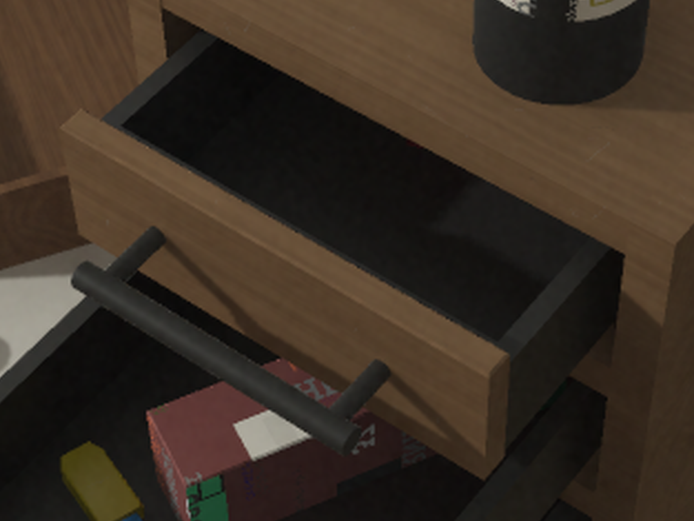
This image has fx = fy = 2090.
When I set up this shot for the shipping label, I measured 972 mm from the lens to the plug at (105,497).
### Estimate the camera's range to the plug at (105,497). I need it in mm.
972

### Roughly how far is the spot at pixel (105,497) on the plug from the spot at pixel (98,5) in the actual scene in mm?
761

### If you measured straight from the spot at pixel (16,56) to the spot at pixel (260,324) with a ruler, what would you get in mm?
774

